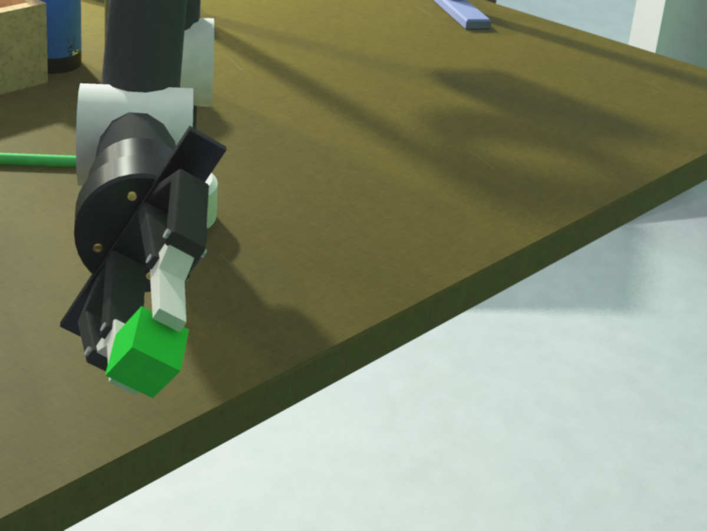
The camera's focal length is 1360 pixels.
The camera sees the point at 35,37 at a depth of 122 cm.
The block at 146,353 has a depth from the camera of 58 cm.
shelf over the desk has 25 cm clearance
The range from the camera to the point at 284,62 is 136 cm.
